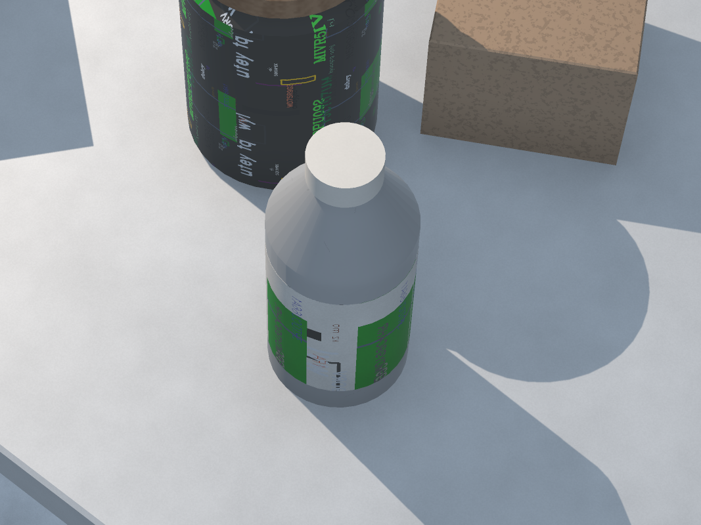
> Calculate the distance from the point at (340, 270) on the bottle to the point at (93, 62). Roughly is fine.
24 cm
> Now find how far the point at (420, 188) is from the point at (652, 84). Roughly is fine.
13 cm
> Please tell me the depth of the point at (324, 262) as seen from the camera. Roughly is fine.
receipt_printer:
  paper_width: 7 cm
76 cm
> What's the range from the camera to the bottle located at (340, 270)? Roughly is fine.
76 cm
